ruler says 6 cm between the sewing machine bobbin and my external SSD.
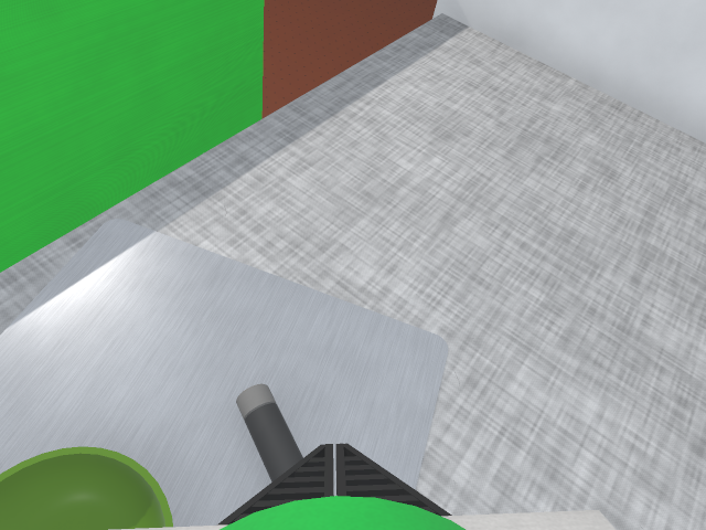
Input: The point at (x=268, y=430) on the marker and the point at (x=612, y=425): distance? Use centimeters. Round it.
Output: 20 cm.
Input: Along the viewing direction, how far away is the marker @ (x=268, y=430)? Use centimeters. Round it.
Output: 25 cm.
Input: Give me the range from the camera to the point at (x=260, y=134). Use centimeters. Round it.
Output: 41 cm.
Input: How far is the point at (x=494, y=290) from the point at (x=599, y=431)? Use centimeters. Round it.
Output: 10 cm.
